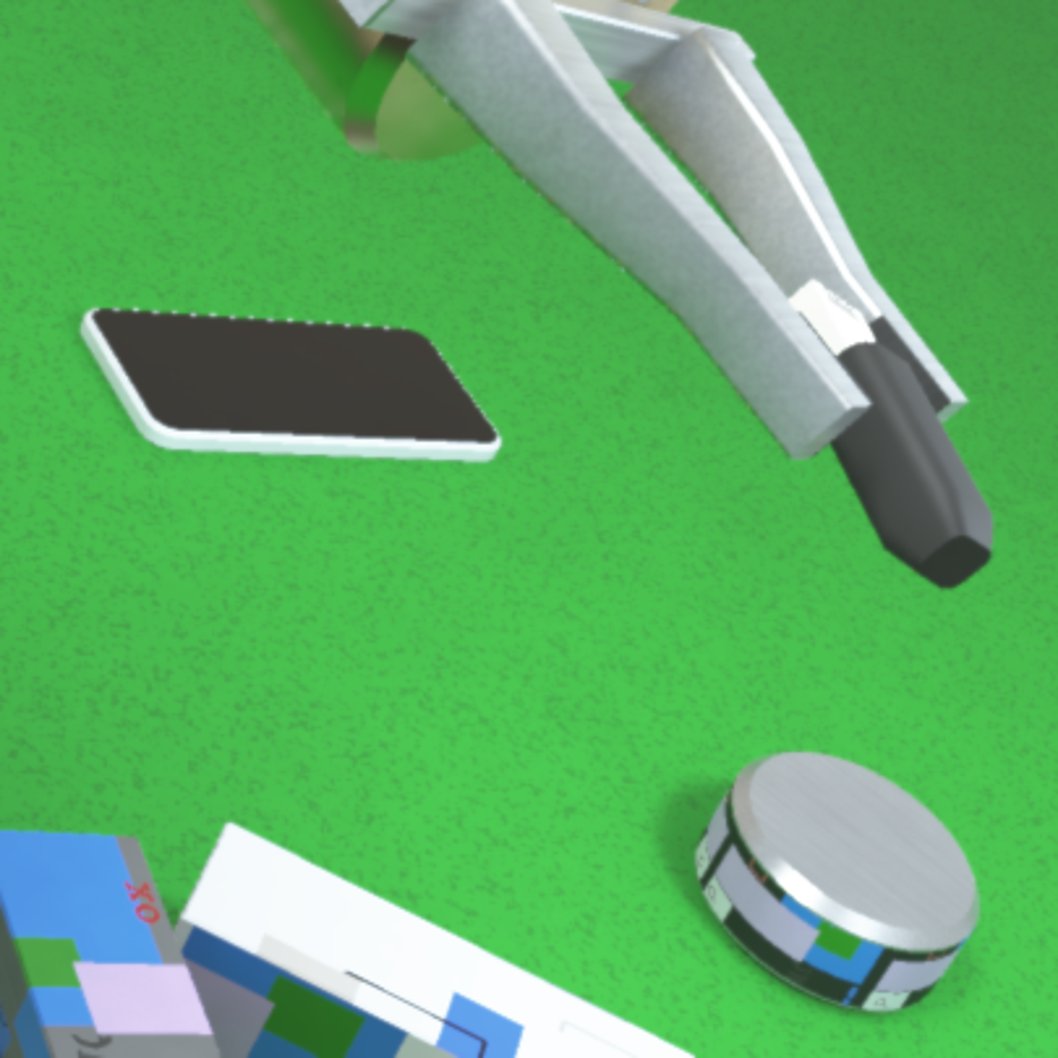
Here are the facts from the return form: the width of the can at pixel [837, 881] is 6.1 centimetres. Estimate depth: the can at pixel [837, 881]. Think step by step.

Physical size ≈ 6.1 cm, as given
Endpoints: (721, 805), (951, 959)
Size in pixels = √((951 − 721)² + (959 − 805)²) = 277 px
Focal length ≈ 3050 px
Distance from the camera = focal length × physical size ÷ size in pixels = 3050 × 6.1 ÷ 277 = 67.2 cm
